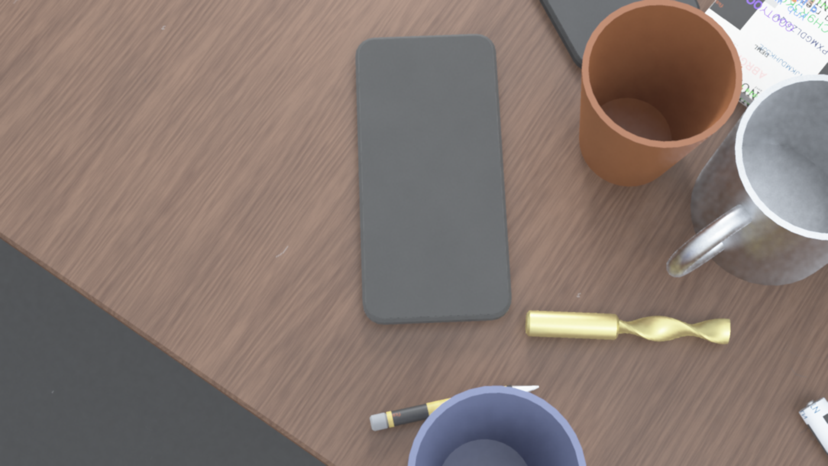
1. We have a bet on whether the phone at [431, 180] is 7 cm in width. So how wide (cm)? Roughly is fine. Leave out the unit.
8
